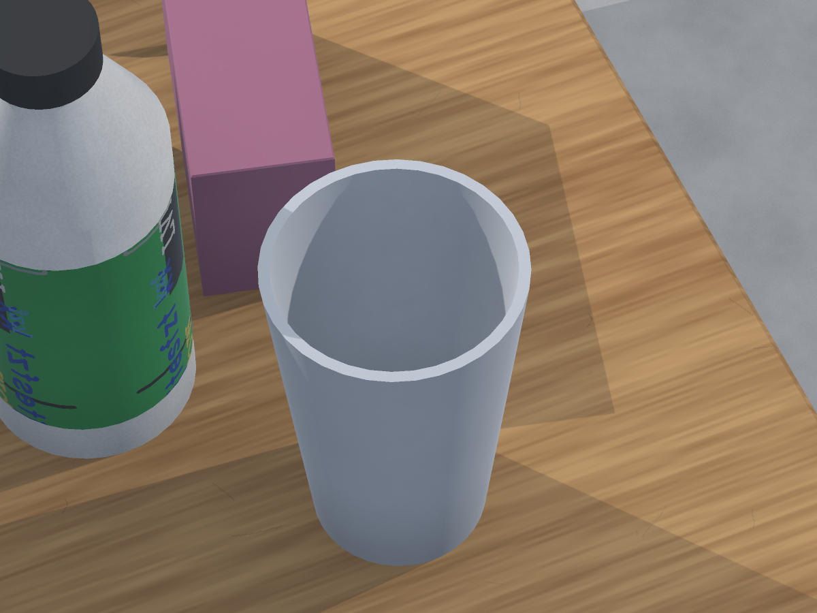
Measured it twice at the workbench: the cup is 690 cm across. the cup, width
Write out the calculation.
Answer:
690 cm can't be right, so I'll go by the picture.
Distance: about 82.7 cm
Opposite edges: (284, 389), (520, 330)
Size in the image = sqrt((520 - 284)^2 + (389 - 330)^2) = 243 px
Focal length: about 3290 px
Physical size = distance * size in the image / focal length = 82.7 * 243 / 3290 = 6.1 cm
